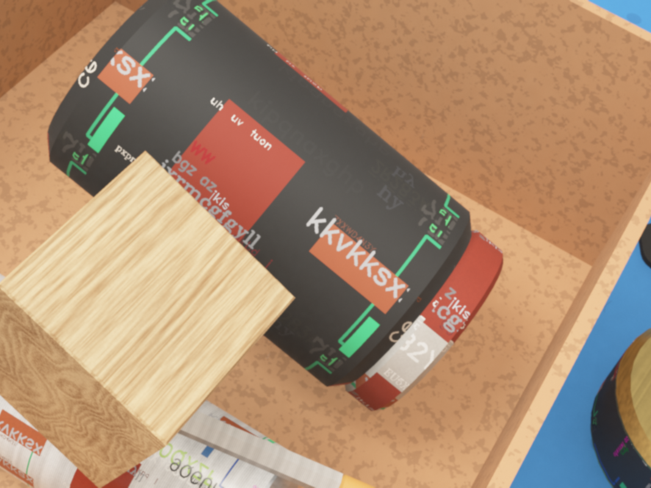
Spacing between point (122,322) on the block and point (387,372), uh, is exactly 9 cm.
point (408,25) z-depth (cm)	37
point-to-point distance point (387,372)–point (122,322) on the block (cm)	9
